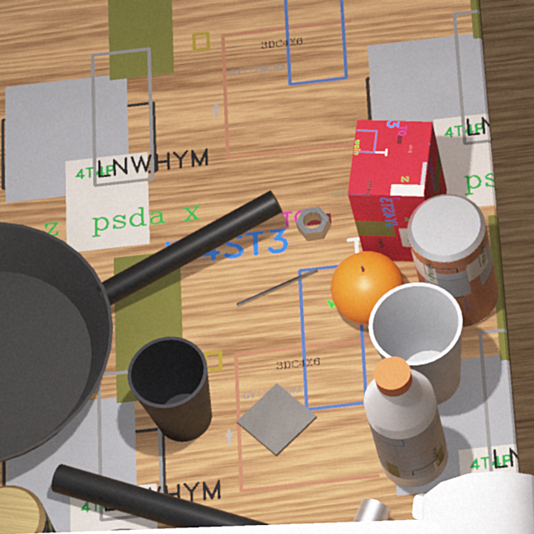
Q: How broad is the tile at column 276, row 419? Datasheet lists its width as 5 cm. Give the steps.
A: Physical size ≈ 5.0 cm (your figure)
There's nothing to calculate: the width is 5.0 cm.
